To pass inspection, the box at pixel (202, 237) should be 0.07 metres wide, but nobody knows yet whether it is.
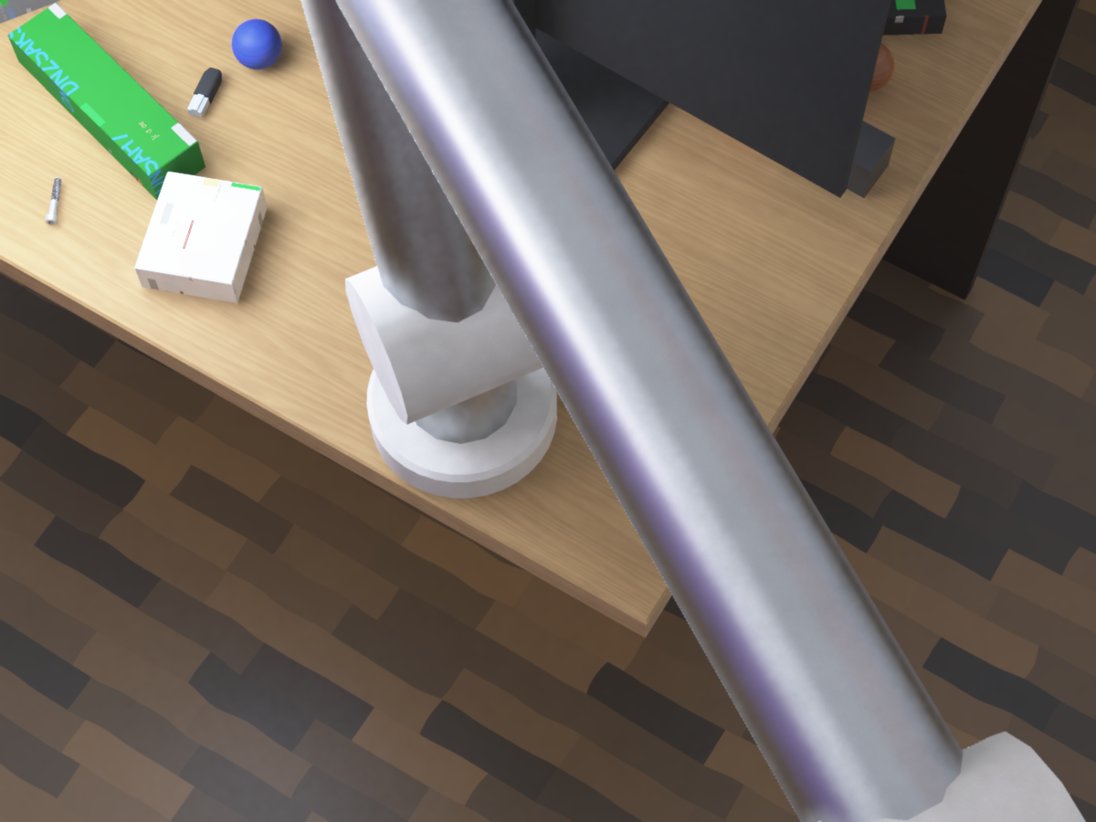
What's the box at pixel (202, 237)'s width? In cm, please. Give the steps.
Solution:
Distance ≈ 142.8 cm
Opposite edges: (151, 221), (252, 252)
Span in pixels = √((252 - 151)² + (252 - 221)²) = 106 px
Focal length ≈ 1900 px
Actual span = distance · span in pixels / focal length = 142.8 · 106 / 1900 = 8.0 cm
